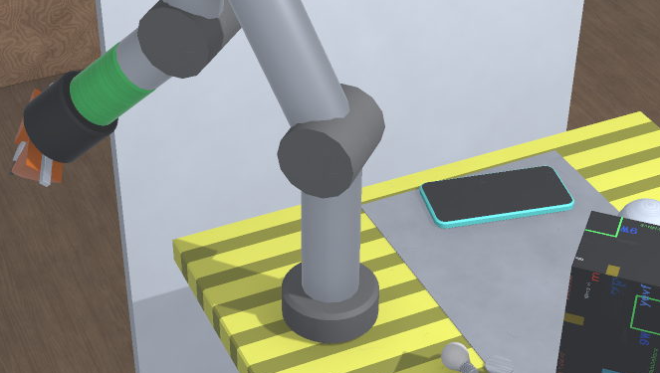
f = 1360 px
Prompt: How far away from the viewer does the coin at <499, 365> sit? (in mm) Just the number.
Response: 1169

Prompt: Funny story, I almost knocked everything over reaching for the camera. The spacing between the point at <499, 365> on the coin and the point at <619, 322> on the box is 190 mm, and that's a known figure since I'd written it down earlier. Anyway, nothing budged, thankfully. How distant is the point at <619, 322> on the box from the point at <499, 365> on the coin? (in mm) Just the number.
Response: 190

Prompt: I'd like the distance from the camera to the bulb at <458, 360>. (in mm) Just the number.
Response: 1129

